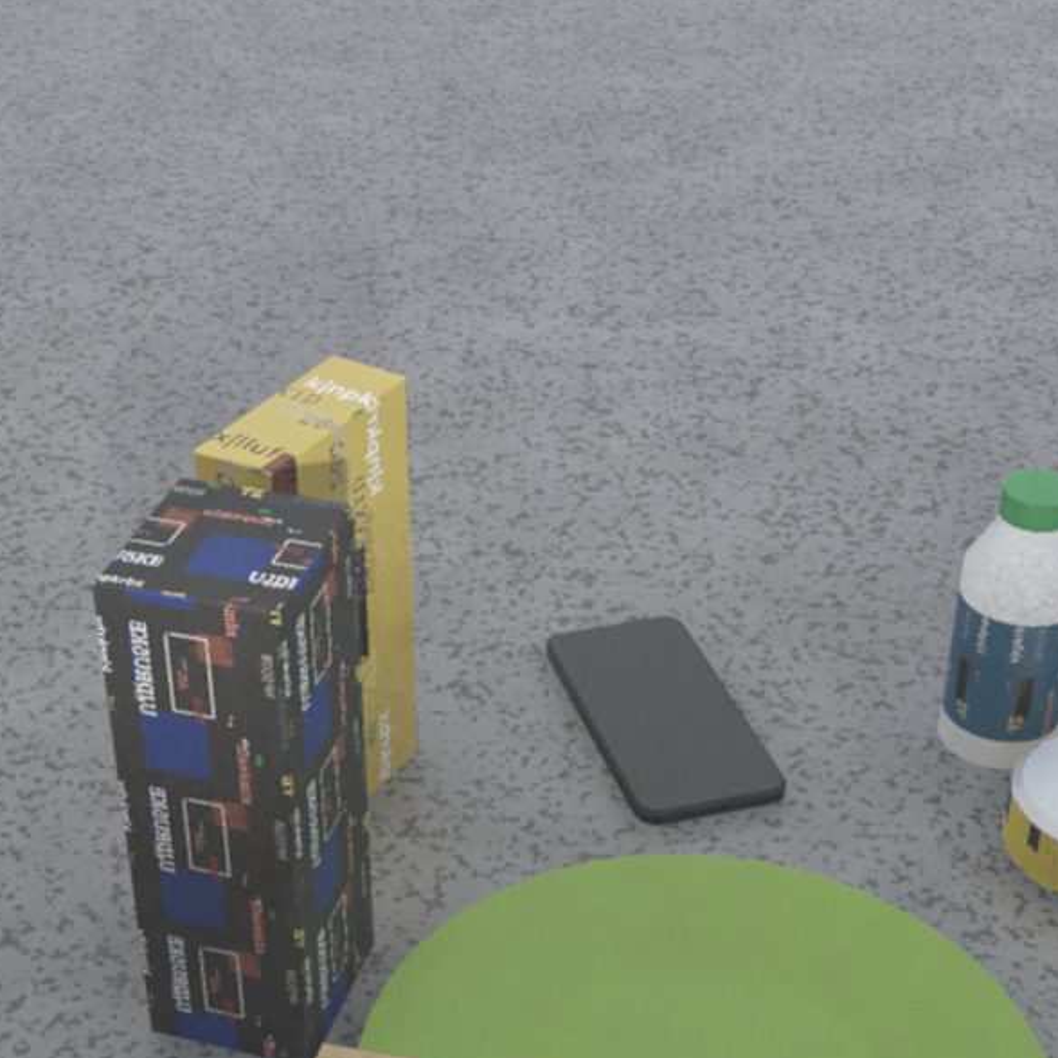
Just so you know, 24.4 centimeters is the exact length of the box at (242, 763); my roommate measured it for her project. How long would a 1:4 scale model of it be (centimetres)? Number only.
6.1
